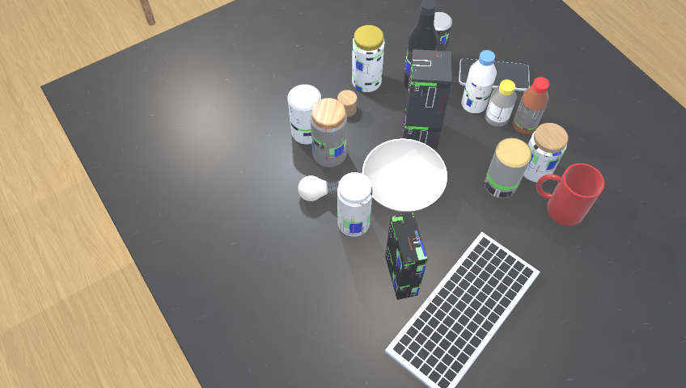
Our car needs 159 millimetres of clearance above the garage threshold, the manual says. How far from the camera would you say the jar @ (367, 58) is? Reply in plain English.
Around 1335 millimetres.
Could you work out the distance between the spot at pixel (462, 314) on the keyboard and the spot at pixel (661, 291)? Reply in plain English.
Roughly 377 millimetres.
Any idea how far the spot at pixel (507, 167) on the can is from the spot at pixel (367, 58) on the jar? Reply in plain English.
Roughly 365 millimetres in a straight line.
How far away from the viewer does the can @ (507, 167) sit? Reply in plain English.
The camera is 1206 millimetres from the can @ (507, 167).
